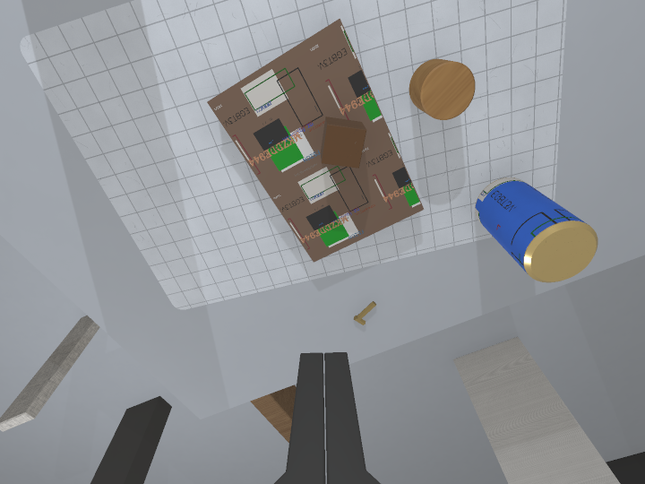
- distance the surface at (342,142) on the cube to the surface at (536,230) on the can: 0.19 meters
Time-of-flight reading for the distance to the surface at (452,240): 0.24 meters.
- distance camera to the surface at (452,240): 0.24 meters
